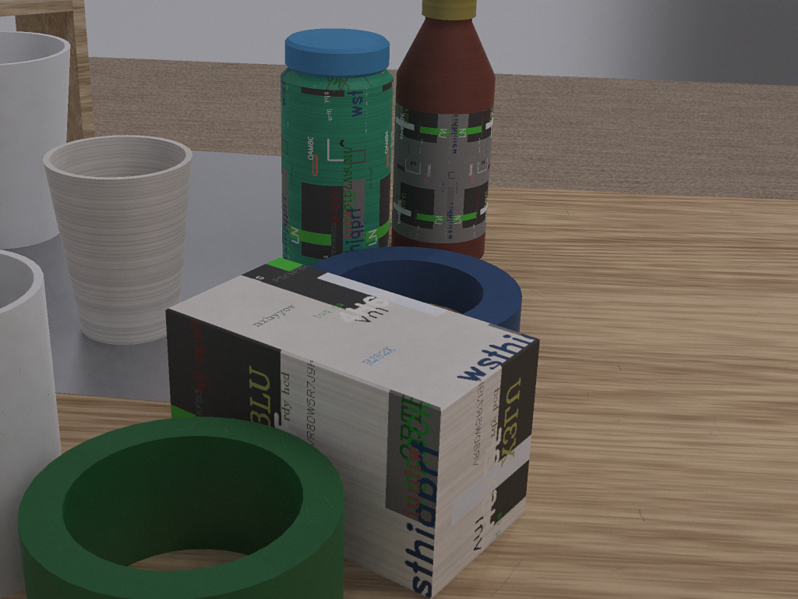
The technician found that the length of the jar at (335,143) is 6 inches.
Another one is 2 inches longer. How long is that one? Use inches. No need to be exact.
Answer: 8 inches
